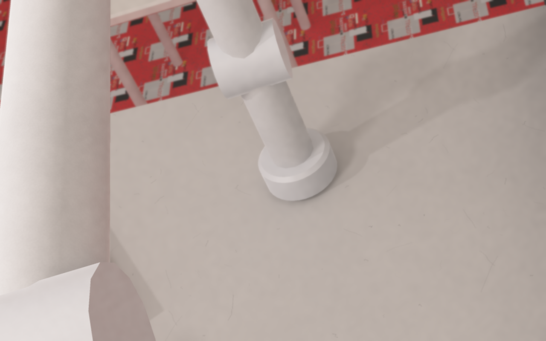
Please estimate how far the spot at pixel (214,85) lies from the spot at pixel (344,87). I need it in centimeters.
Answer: About 158.2 centimetres.
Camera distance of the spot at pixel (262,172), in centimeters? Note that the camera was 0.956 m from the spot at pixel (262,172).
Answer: 95.6 centimetres.
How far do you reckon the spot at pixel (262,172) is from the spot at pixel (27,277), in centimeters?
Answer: About 64.3 centimetres.
